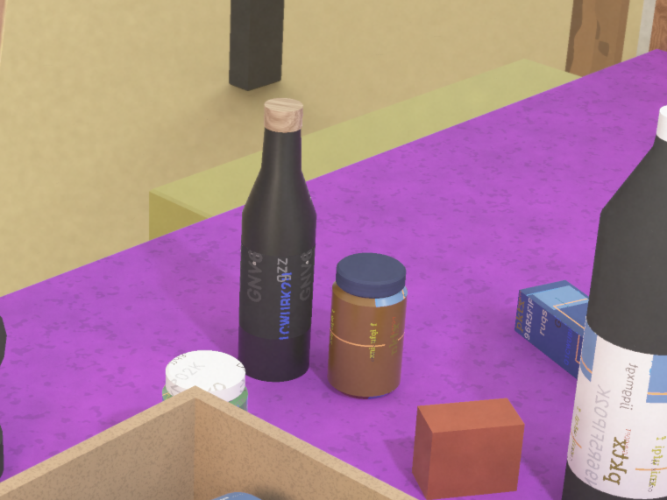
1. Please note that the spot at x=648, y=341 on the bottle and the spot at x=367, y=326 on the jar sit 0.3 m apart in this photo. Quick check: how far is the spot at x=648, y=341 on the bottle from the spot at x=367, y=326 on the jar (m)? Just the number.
0.3
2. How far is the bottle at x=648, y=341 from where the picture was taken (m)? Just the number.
1.22
